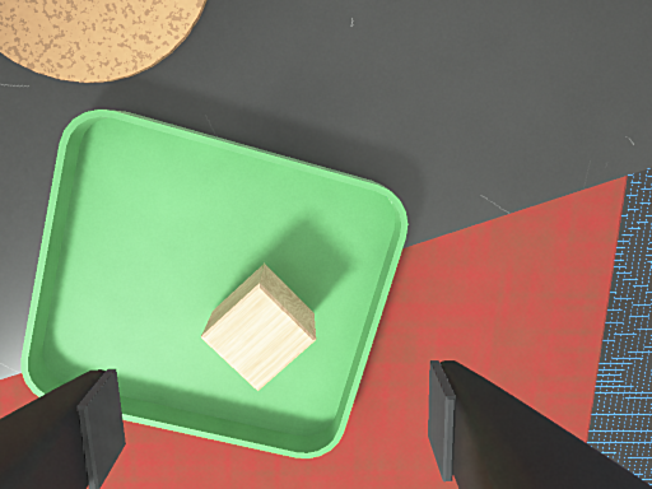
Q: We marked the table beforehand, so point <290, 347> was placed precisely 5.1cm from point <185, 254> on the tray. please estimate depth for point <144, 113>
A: Approx. 18cm
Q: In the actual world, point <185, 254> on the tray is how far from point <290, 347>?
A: 5.1cm
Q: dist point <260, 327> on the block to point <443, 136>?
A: Approx. 9cm
